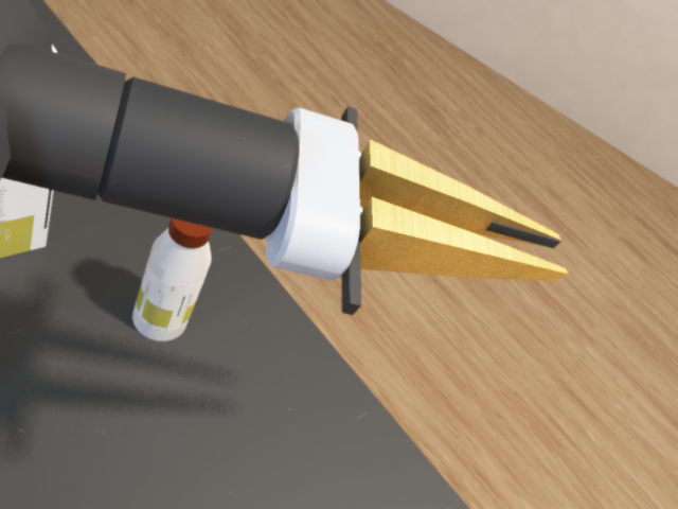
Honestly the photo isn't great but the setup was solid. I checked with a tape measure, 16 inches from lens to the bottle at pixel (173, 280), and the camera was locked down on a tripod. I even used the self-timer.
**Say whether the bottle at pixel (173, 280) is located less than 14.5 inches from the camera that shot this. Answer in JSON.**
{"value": false}

